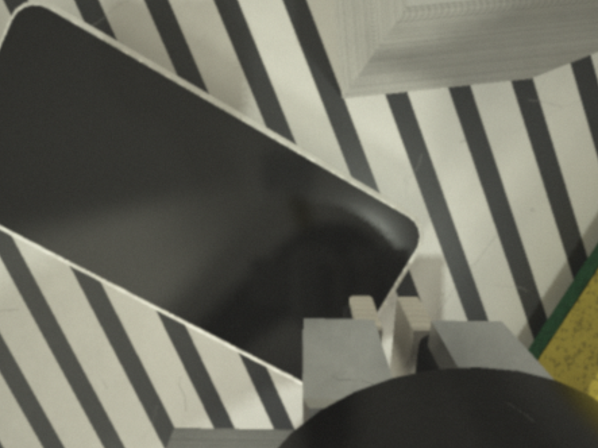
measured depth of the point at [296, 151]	5.1 in
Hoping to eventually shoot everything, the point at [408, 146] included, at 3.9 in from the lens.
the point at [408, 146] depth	5.5 in
